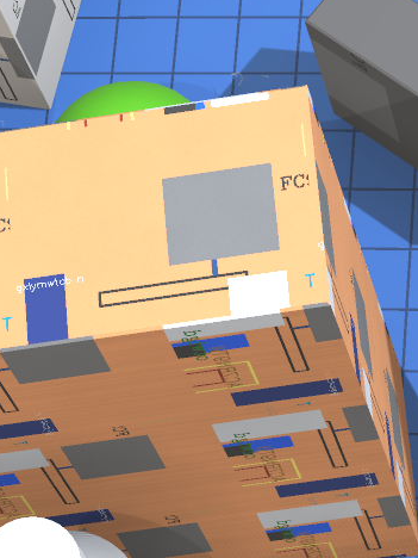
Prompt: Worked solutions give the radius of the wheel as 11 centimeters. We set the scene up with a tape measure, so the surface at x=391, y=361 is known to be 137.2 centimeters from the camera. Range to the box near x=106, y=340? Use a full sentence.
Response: The range from the camera to the box near x=106, y=340 is 113.2 centimeters.

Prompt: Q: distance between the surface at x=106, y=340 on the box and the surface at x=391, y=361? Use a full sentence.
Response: Measured point to point, the surface at x=106, y=340 on the box and the surface at x=391, y=361 are 26.6 centimeters apart.

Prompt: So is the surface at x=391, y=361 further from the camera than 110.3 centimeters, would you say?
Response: Yep.

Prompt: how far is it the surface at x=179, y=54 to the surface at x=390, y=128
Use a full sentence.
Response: Measured point to point, the surface at x=179, y=54 and the surface at x=390, y=128 are 12.5 centimeters apart.

